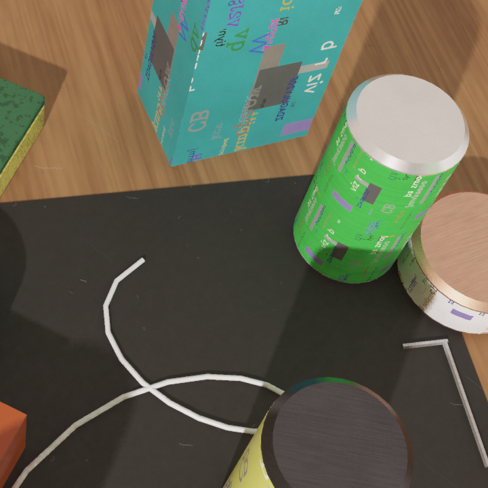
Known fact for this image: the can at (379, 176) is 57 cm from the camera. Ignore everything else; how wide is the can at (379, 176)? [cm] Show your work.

Depth = 57.0 cm, as given
Endpoints: (327, 146), (426, 211)
Apparent span = √((426 - 327)² + (211 - 146)²) = 118 px
Focal length ≈ 1000 px
Physical span = depth · apparent span / focal length = 57.0 · 118 / 1000 = 6.7 cm
